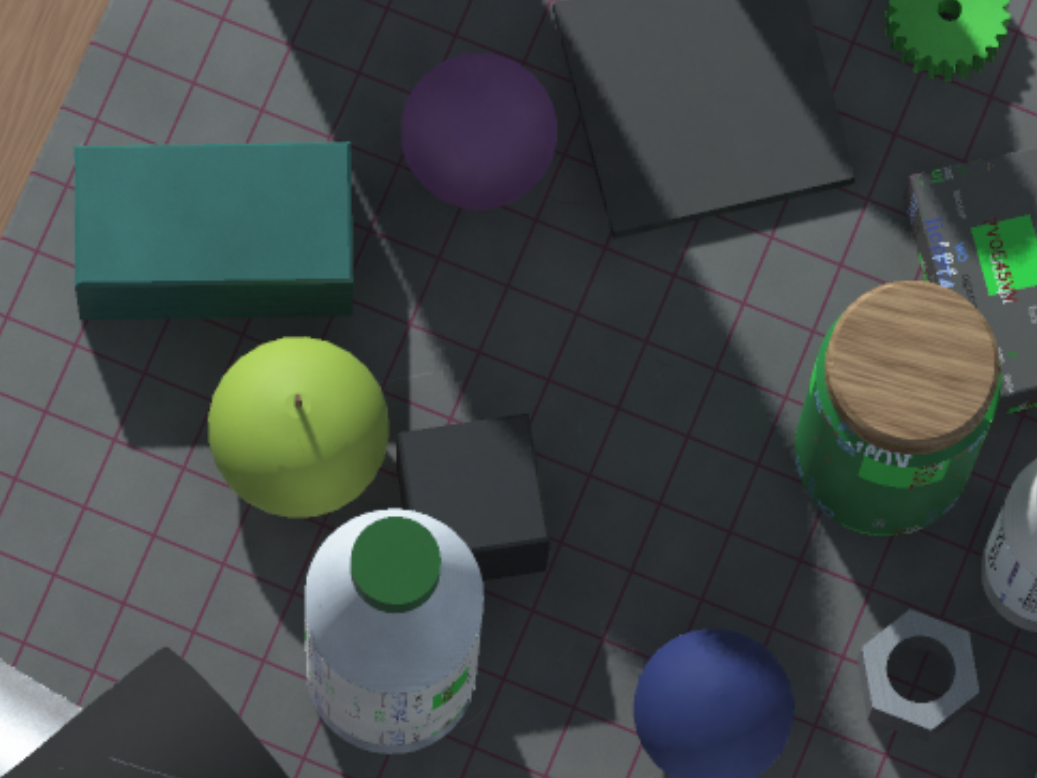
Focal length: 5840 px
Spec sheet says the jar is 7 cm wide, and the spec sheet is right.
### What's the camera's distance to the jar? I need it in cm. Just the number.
224

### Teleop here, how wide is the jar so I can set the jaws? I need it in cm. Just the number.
7

